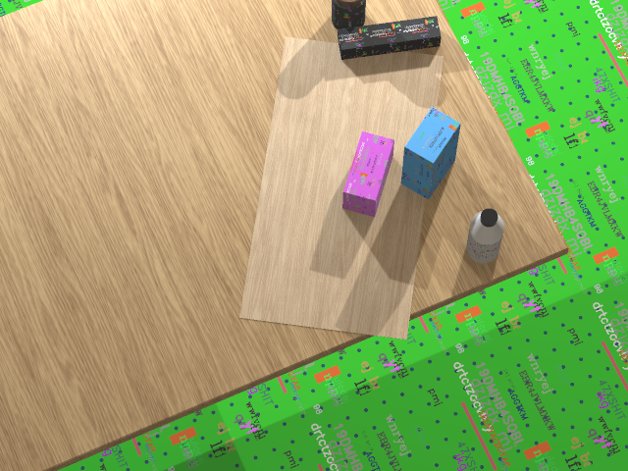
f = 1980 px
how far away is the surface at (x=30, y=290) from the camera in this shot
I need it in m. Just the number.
3.5
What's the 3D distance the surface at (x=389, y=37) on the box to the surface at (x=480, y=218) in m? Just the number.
0.4
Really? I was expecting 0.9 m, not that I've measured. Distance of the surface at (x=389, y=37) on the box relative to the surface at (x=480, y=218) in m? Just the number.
0.4
